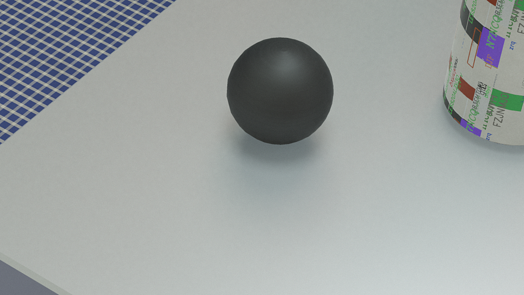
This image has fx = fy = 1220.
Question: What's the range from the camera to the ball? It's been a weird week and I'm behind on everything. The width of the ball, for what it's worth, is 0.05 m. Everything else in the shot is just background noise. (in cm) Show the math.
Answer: Physical span = 5.0 cm (from the question)
Edges: (239, 56), (320, 125)
Apparent span = sqrt((320 - 239)^2 + (125 - 56)^2) = 106 px
Distance from the camera = focal length * physical span / apparent span = 1220 * 5.0 / 106 = 57.5 cm
